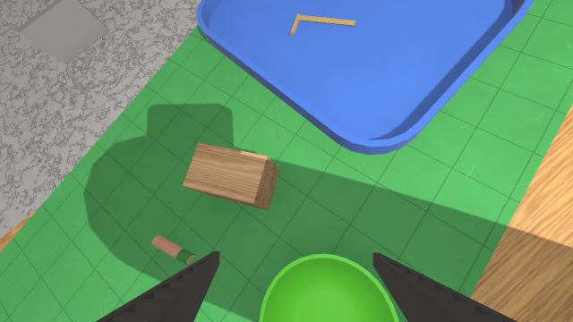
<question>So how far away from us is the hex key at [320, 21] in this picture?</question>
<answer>The range from the camera to the hex key at [320, 21] is 28.6 cm.</answer>
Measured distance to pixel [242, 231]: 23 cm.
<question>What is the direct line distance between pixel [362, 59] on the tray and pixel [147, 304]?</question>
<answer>A string stretched from pixel [362, 59] on the tray to pixel [147, 304] would measure 26.9 cm.</answer>
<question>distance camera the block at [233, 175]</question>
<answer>Along the camera's viewing axis, the block at [233, 175] is 19.6 cm out.</answer>
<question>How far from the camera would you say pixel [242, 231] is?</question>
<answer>The z-distance from the camera to pixel [242, 231] is 23 cm.</answer>
